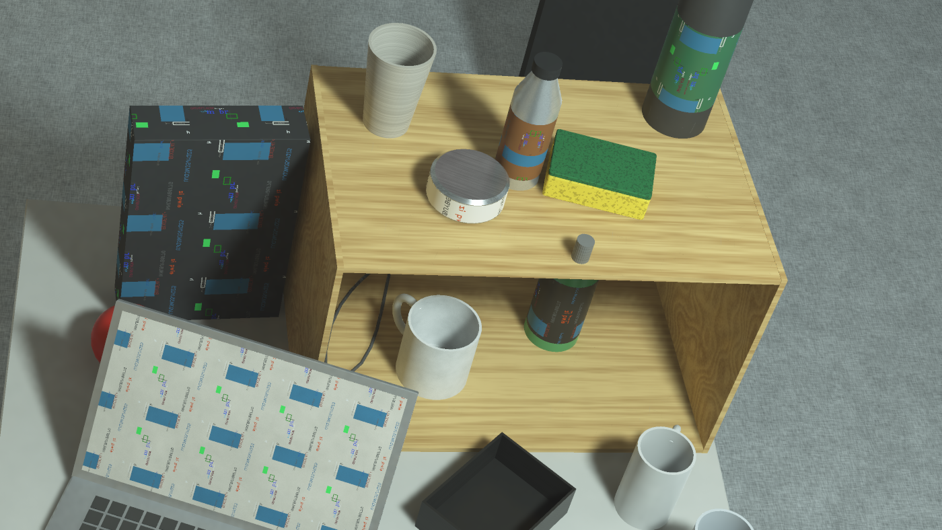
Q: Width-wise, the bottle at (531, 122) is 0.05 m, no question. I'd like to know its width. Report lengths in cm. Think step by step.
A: Actual span ≈ 5.0 cm (as stated)
So the width is 5.0 cm.
